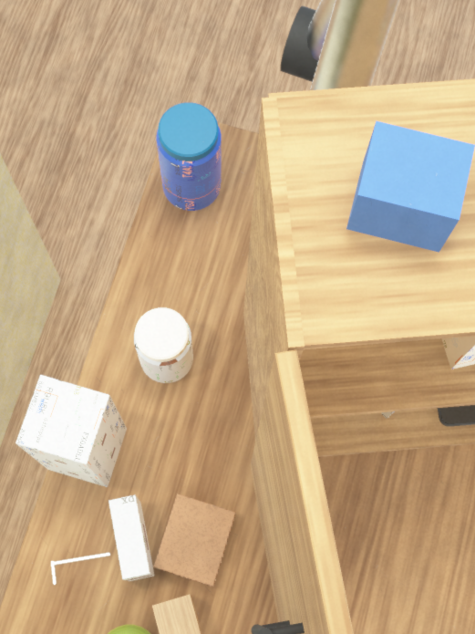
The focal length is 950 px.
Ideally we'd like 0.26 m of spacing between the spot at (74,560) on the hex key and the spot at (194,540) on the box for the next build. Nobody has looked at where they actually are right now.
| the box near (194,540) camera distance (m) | 1.031 |
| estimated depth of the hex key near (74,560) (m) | 1.045 |
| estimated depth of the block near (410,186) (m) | 0.58 |
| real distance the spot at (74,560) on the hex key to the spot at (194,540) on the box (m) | 0.136 |
